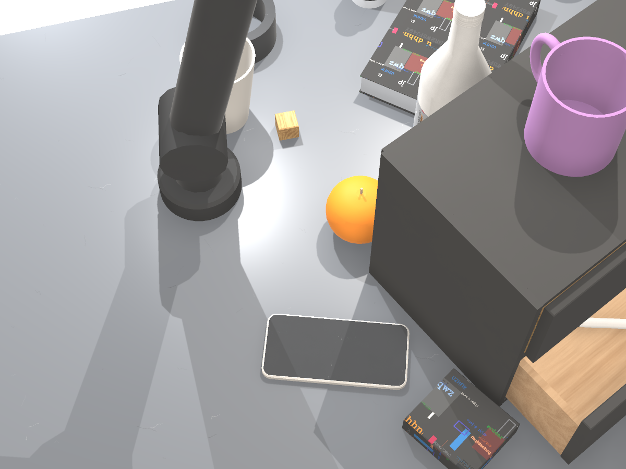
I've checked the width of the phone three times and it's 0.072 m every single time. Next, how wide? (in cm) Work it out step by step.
Real size ≈ 7.2 cm (your figure)
There's nothing to calculate: the width is 7.2 cm.
